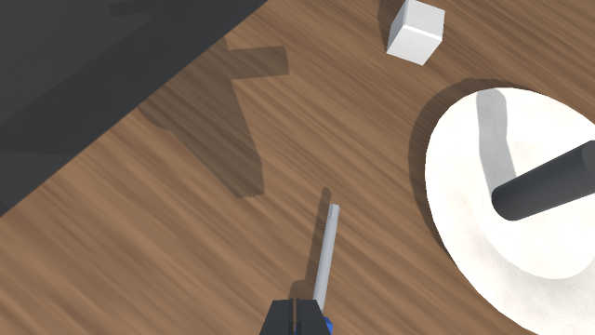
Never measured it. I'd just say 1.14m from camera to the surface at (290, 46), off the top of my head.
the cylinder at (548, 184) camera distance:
0.215m
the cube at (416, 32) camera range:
0.272m
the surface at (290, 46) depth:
0.283m
